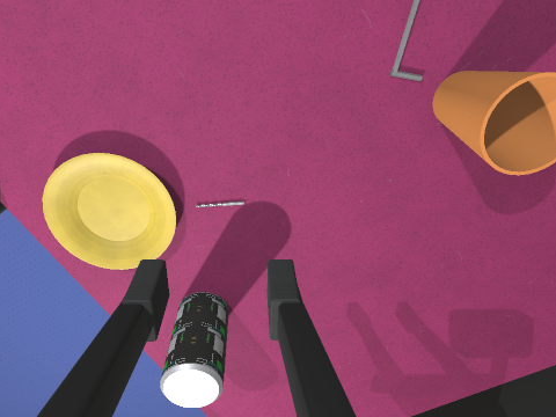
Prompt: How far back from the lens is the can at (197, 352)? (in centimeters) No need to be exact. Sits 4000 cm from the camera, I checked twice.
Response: That 4000 cm doesn't fit this picture. I'd estimate 40 cm.

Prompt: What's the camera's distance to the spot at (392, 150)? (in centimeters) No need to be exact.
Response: It's 42 cm away.

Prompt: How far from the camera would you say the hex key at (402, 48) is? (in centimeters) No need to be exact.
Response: I'd estimate 37 cm.

